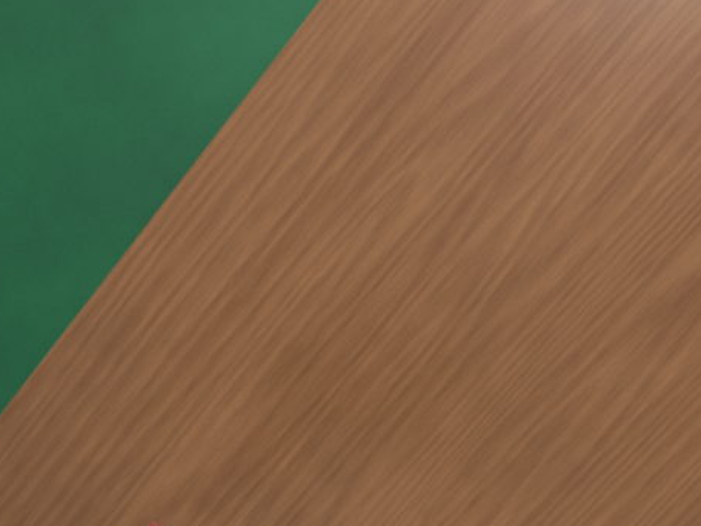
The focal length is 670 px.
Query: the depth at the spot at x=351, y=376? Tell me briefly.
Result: That's 0.208 metres.
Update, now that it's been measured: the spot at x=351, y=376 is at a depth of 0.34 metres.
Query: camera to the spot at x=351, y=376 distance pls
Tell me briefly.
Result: Depth: 0.34 metres.
